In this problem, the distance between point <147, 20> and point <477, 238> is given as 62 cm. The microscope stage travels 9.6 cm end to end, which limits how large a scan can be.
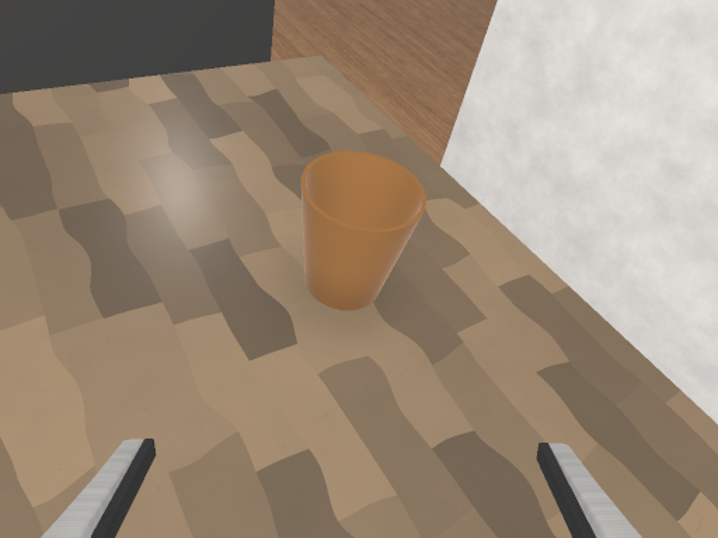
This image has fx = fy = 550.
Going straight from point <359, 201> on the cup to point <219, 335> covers 17.5 cm.
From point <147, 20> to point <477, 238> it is 62 cm.
